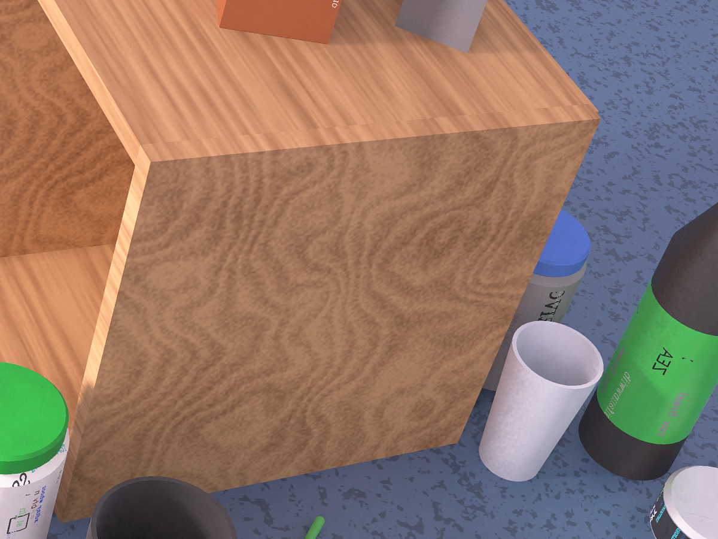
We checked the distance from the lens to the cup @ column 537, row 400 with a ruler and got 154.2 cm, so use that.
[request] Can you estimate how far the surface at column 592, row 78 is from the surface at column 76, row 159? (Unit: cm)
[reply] 80.6 cm
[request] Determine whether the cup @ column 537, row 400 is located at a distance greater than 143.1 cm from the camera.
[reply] Yes
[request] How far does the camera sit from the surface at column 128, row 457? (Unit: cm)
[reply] 142.3 cm
